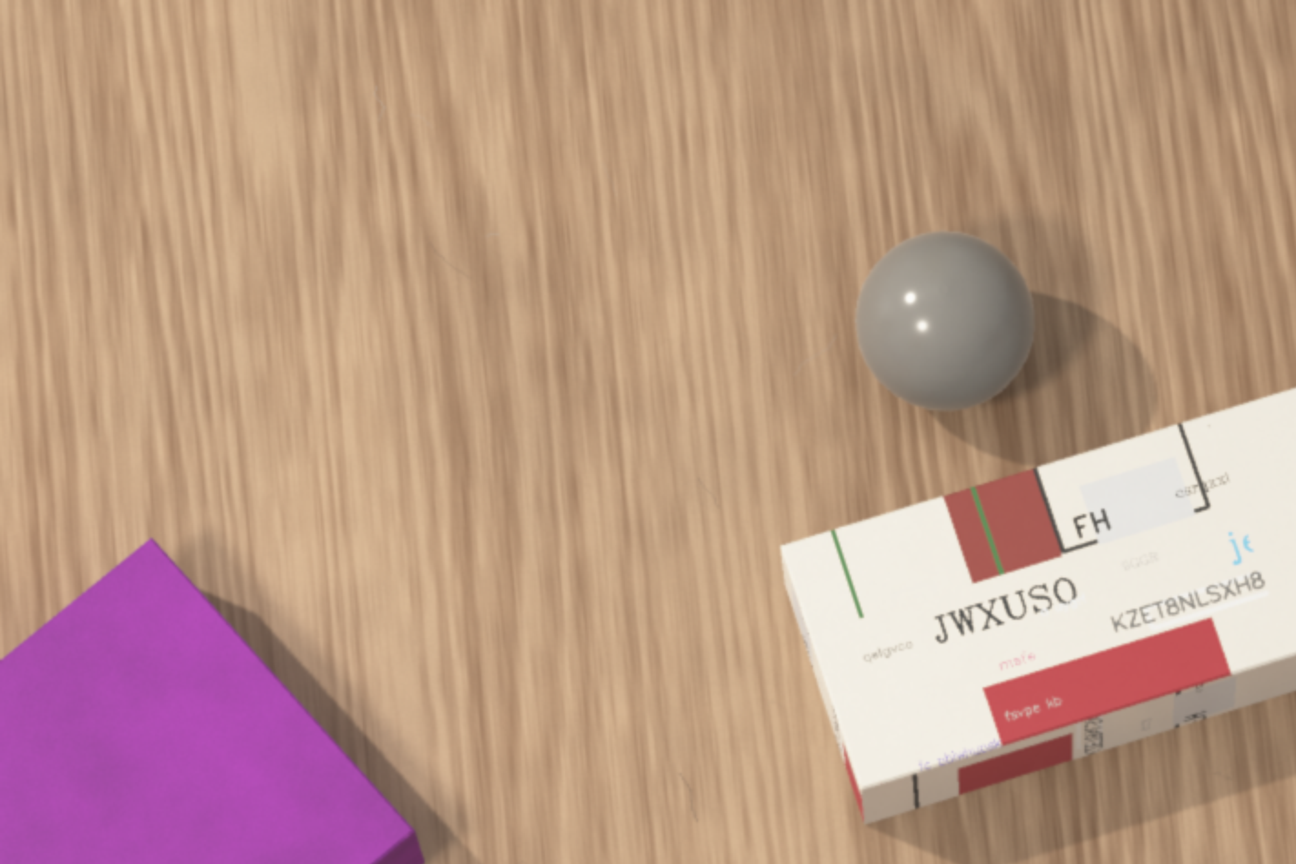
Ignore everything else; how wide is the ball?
6 cm
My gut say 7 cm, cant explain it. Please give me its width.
6 cm
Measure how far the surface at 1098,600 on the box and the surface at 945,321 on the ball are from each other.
10 cm
